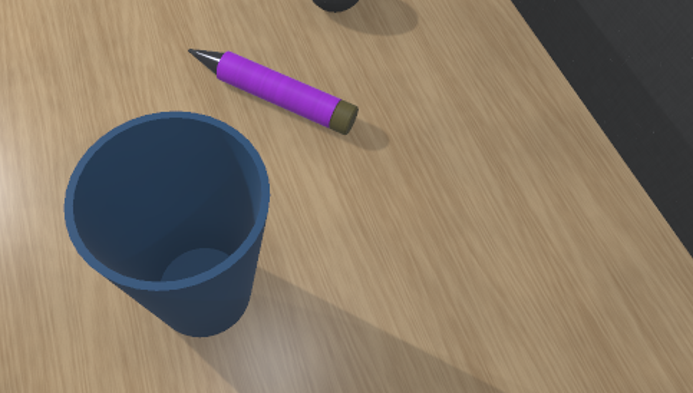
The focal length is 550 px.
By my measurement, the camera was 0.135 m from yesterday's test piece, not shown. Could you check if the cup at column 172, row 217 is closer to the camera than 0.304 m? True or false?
true
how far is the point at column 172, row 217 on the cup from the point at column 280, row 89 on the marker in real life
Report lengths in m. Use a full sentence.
From the point at column 280, row 89 on the marker to the point at column 172, row 217 on the cup it is 0.111 m.
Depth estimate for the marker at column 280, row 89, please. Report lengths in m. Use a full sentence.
The marker at column 280, row 89 has a depth from the camera of 0.325 m.
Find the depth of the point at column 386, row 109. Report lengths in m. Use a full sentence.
The range from the camera to the point at column 386, row 109 is 0.348 m.
